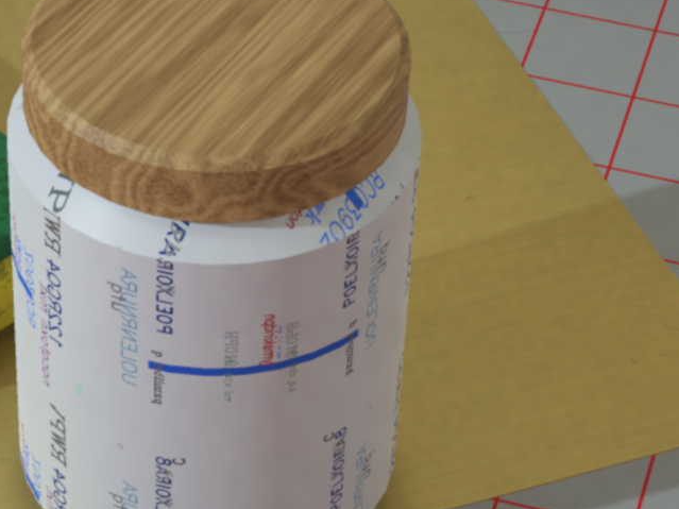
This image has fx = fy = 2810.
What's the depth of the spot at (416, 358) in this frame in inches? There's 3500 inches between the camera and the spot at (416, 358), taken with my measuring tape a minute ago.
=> Roughly 23.3 inches. The 3500 inches figure must have the wrong number or unit.
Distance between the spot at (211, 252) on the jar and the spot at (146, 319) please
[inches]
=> 0.8 inches
